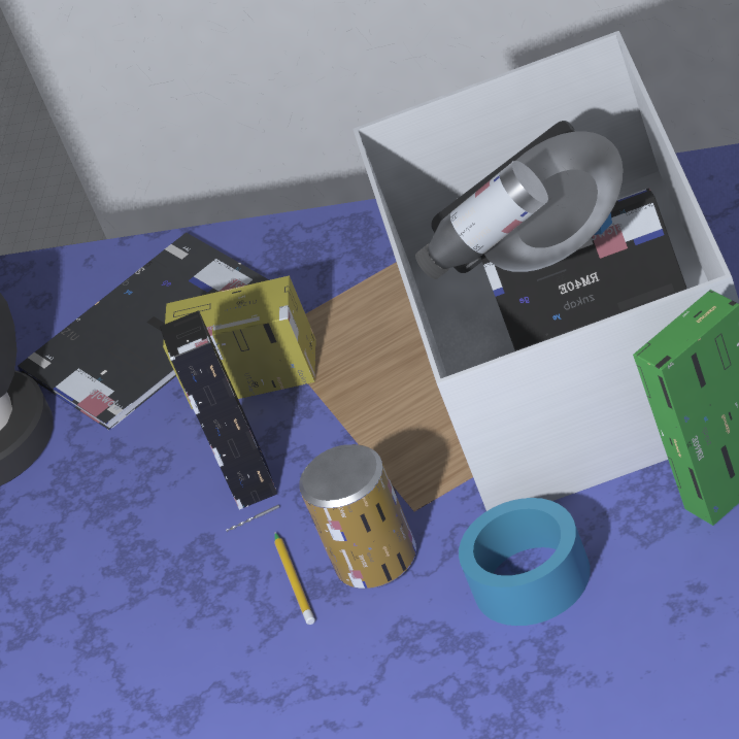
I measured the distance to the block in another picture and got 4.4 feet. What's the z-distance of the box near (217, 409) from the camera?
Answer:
The box near (217, 409) sits about 9.7 feet away.
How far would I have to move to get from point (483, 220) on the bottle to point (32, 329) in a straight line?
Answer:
About 1.8 feet.
